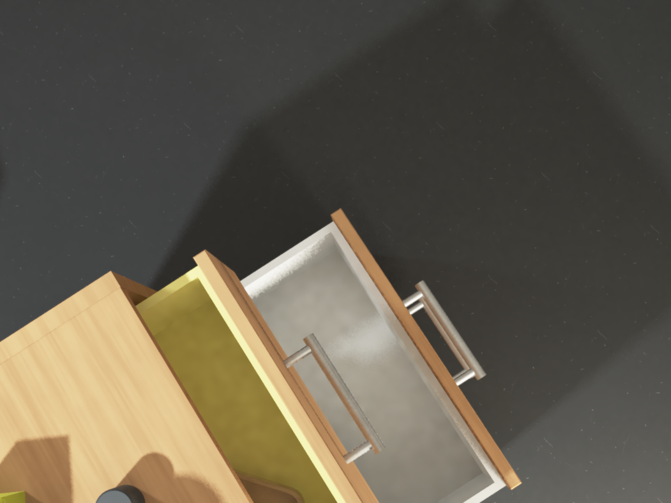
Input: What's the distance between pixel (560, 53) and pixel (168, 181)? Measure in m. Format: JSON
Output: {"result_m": 0.56}
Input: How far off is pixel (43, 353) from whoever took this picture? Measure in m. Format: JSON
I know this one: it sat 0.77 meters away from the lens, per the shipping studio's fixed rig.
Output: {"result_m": 0.77}
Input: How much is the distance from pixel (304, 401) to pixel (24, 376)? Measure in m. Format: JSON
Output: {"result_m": 0.227}
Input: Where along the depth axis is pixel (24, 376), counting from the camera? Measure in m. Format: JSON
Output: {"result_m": 0.768}
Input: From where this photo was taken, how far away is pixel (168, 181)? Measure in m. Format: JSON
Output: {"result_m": 1.328}
